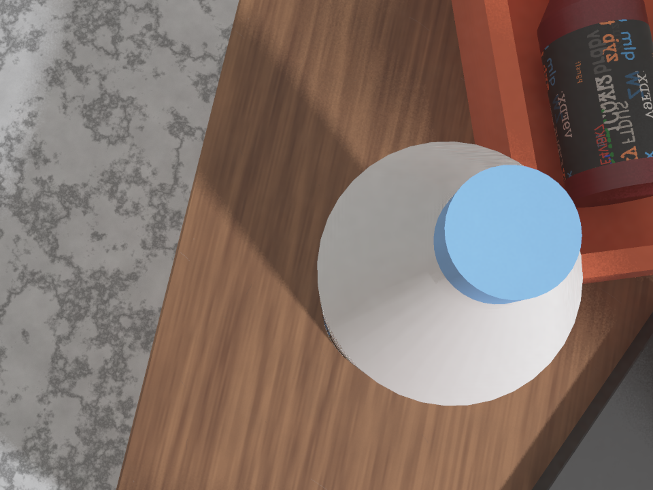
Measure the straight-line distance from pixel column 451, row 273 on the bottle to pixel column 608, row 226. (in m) 0.346 metres
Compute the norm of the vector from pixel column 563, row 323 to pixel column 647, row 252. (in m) 0.206 metres
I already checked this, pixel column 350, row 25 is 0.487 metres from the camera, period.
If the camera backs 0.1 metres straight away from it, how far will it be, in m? 0.587 metres
